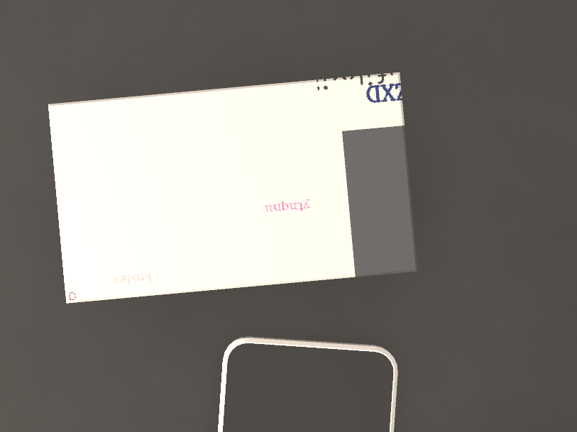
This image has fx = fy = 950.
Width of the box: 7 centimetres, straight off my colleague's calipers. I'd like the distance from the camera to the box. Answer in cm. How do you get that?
Actual size ≈ 7.0 cm (given)
Opposite edges: (223, 88), (242, 286)
Size in pixels = √((242 − 223)² + (286 − 88)²) = 199 px
Depth = focal length × actual size / size in pixels = 950 × 7.0 / 199 = 33.4 cm
